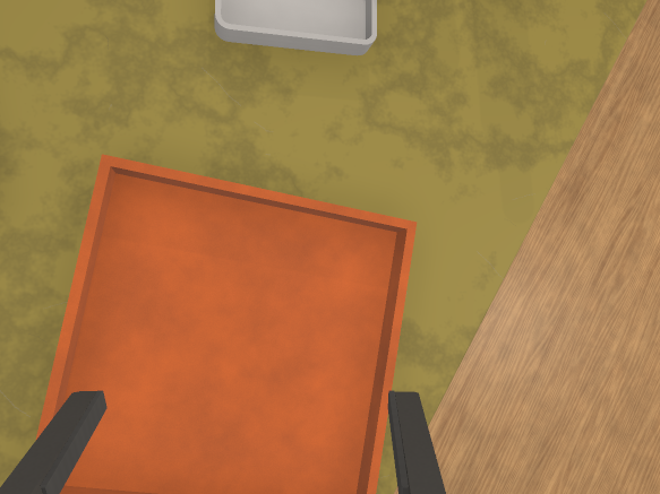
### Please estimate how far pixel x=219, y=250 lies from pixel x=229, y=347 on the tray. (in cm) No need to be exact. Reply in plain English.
Roughly 8 cm.

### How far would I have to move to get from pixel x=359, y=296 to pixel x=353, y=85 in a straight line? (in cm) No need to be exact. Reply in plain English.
The distance is about 19 cm.

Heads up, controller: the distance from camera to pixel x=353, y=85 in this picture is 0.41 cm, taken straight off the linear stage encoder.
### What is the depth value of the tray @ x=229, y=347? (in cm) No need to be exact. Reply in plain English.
The tray @ x=229, y=347 sits about 45 cm away.

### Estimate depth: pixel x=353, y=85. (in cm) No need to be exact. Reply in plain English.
0.41 cm can't be right. It looks like about 49 cm.

